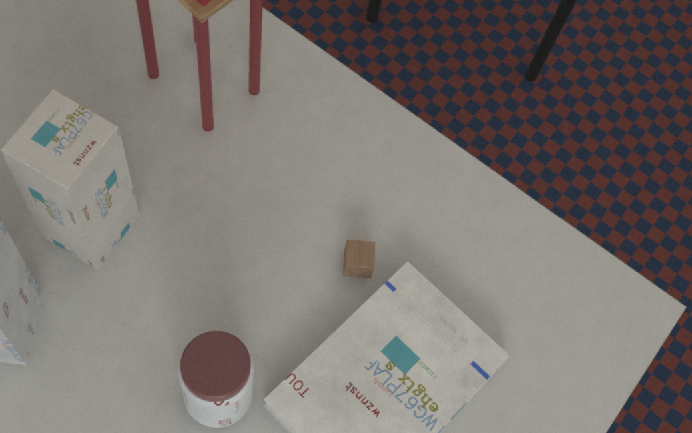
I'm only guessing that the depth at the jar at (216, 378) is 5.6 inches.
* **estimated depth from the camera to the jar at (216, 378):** 32.8 inches.
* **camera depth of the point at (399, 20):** 85.3 inches.
